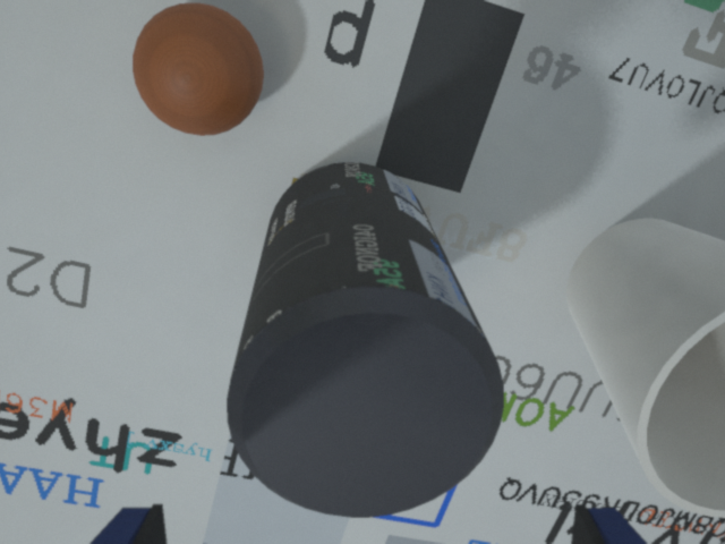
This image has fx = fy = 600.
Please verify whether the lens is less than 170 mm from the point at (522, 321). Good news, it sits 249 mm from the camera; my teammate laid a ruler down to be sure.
No.
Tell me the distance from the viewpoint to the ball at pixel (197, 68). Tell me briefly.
Depth: 166 mm.
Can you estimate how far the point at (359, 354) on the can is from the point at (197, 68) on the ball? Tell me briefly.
Straight line: 97 mm.
